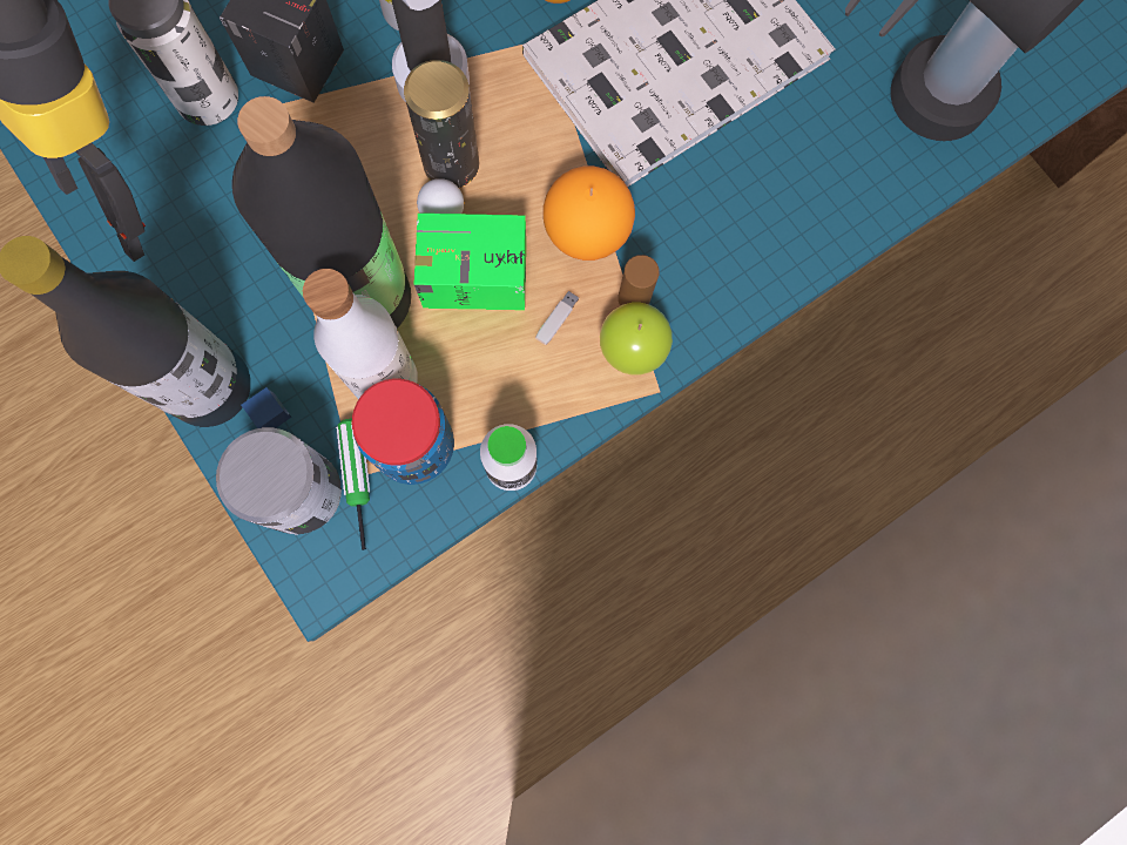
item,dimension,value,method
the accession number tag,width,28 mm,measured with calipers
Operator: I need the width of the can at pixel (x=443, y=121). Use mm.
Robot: 50 mm
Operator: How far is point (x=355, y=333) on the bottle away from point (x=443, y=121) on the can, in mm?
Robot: 209 mm
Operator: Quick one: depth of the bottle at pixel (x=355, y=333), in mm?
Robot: 657 mm
